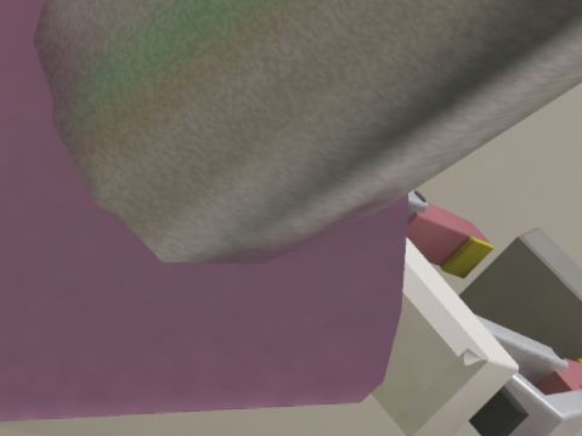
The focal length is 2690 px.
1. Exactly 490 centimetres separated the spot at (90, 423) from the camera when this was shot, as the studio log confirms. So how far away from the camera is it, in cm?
490 centimetres
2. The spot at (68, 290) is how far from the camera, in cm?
roughly 47.1 centimetres
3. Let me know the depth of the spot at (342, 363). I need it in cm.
roughly 49.6 centimetres
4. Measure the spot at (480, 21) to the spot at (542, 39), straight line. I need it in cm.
roughly 1.1 centimetres
